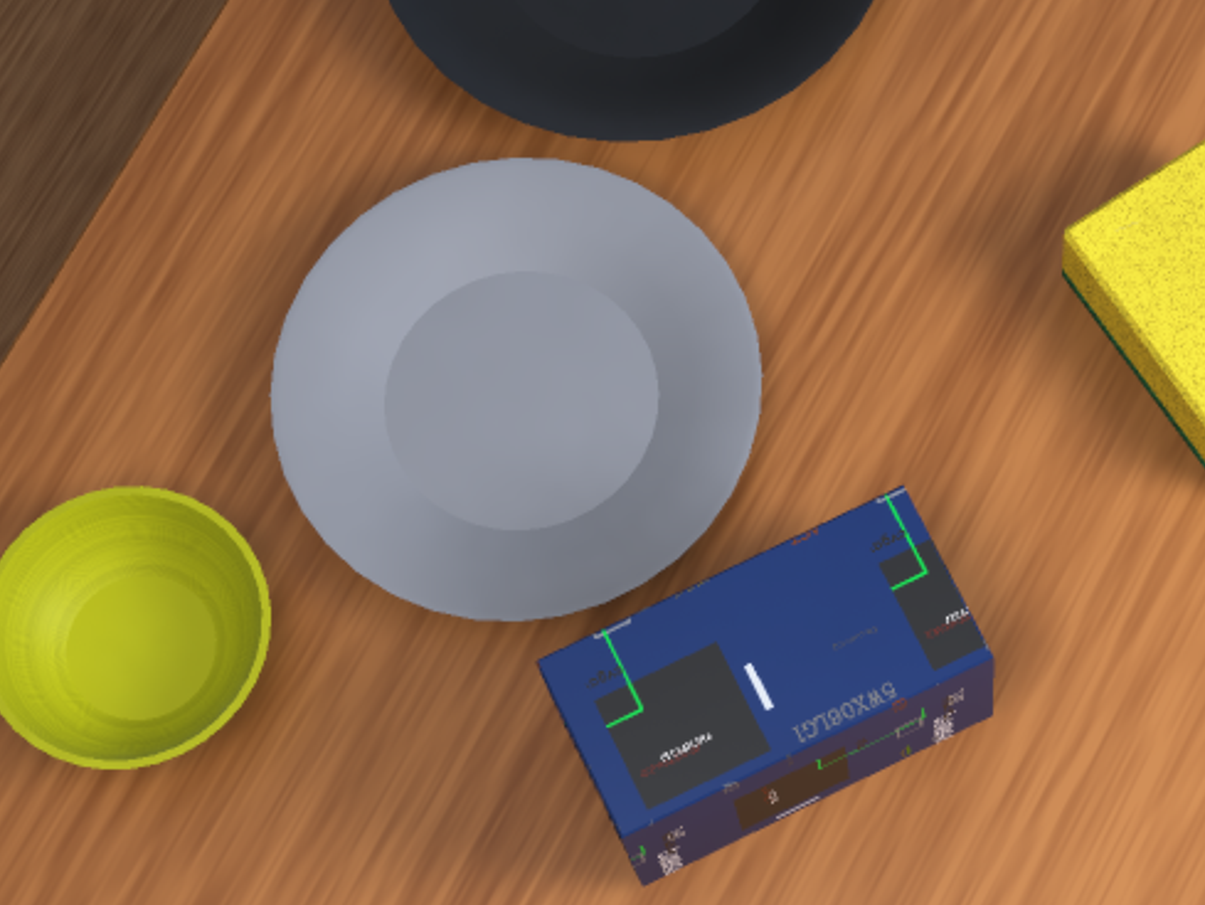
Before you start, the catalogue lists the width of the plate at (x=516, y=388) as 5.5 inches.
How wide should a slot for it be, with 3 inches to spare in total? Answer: 8.5 inches.
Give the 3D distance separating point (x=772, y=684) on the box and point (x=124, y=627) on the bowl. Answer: Roughly 7.9 inches.
